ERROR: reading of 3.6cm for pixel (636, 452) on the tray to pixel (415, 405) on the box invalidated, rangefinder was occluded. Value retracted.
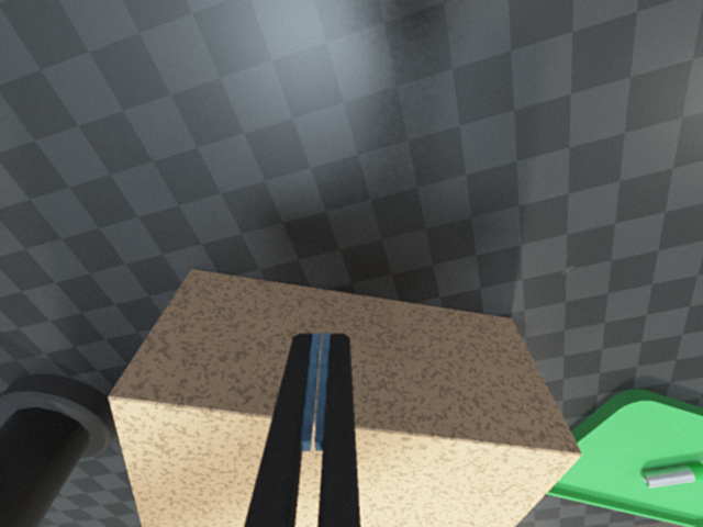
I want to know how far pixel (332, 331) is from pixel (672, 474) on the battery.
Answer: 36.7cm
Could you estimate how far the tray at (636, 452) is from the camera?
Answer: 34.3cm
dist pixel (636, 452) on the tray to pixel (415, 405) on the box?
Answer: 29.8cm
